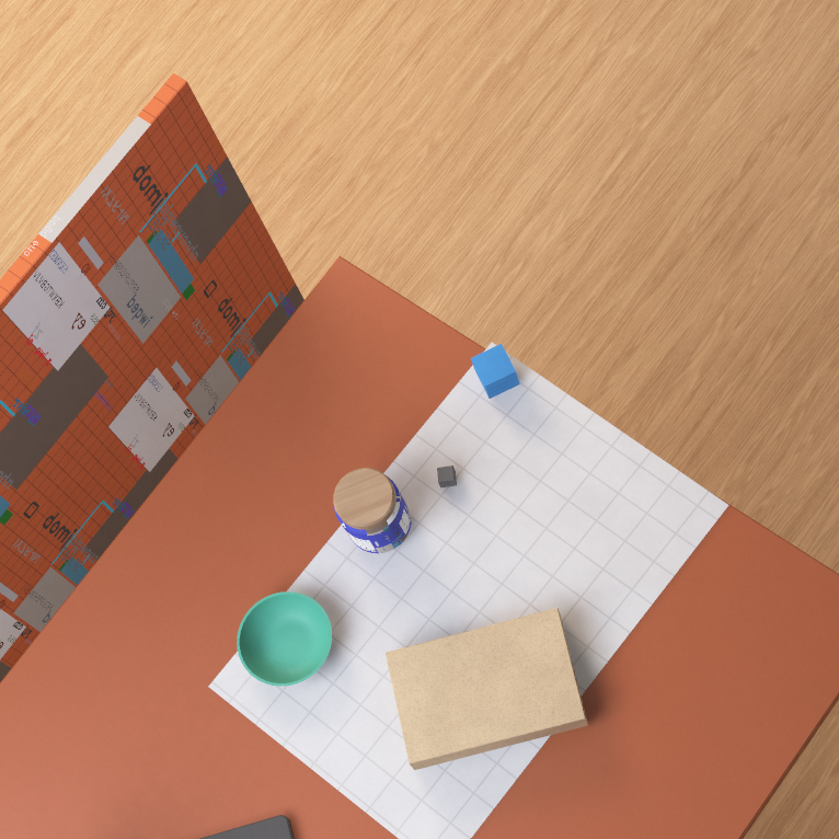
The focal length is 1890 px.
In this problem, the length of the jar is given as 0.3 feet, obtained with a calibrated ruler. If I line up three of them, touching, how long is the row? 0.9 feet
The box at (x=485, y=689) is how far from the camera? 6 feet
